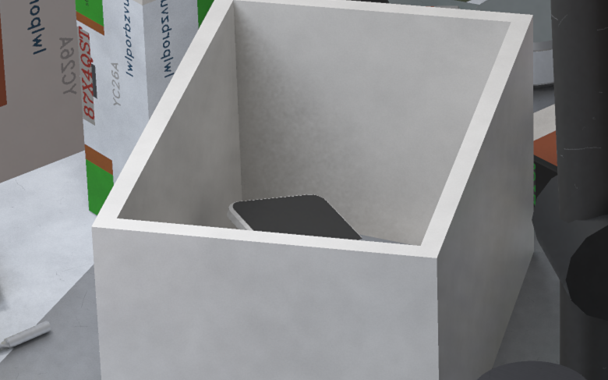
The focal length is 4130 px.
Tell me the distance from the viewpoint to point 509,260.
2.55 metres
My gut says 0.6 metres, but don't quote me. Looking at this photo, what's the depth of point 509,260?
2.55 metres
